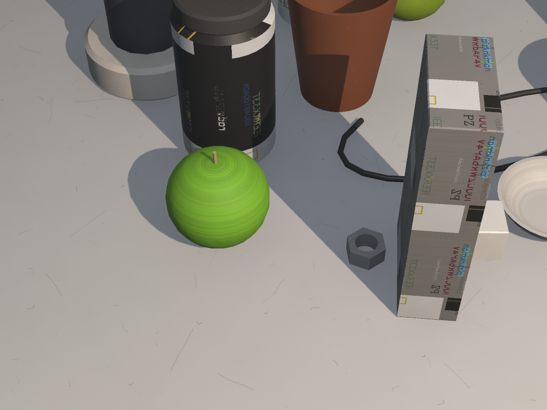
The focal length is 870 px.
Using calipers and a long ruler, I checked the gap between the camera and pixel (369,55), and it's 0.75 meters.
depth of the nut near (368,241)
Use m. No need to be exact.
about 0.69 meters

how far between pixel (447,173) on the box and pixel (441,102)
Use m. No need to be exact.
about 0.04 meters

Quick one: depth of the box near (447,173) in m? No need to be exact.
about 0.53 meters

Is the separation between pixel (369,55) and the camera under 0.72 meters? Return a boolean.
false

